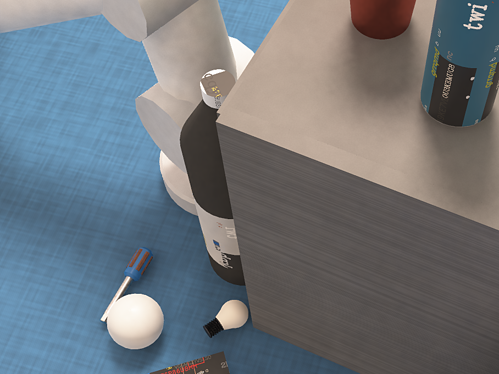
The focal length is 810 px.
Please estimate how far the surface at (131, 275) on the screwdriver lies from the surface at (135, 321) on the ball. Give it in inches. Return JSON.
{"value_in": 3.4}
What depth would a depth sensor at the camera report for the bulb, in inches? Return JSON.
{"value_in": 35.3}
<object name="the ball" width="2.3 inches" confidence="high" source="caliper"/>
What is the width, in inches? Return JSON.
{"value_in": 2.3}
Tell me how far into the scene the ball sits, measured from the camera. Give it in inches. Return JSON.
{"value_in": 33.8}
